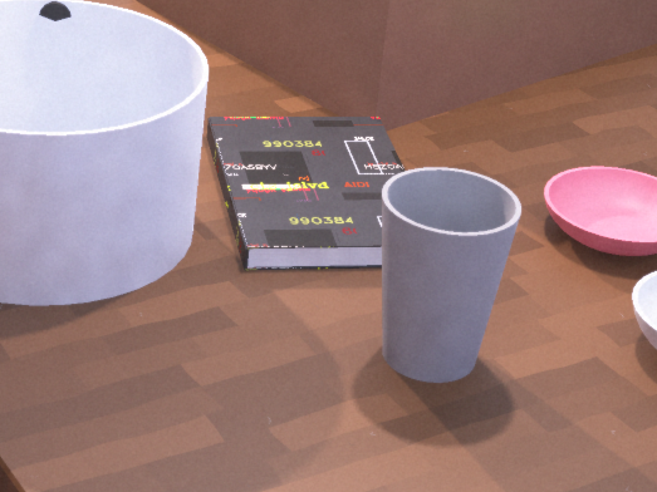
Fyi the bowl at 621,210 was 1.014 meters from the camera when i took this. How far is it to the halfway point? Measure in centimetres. 50.7 cm
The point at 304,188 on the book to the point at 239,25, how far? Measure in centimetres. approximately 21.4 cm
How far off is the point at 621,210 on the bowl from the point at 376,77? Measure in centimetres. approximately 17.3 cm
